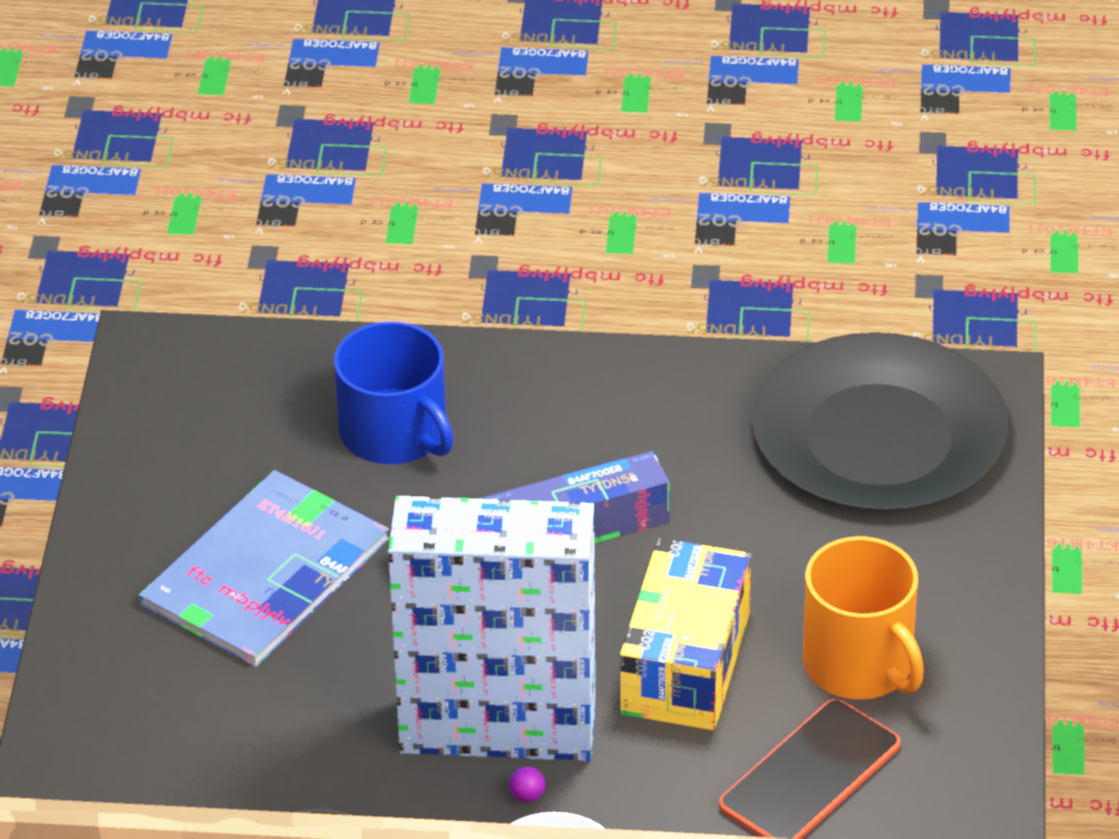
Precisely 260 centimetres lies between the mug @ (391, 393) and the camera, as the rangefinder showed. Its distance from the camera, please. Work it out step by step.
Distance: about 260.0 cm (as stated)
No estimate is needed, so the answer is 260.0 cm.
